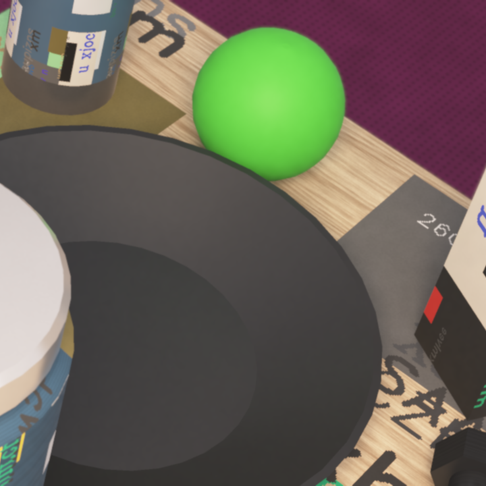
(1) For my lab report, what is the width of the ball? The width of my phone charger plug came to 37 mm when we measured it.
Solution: 55 mm
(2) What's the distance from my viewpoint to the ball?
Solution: 633 mm
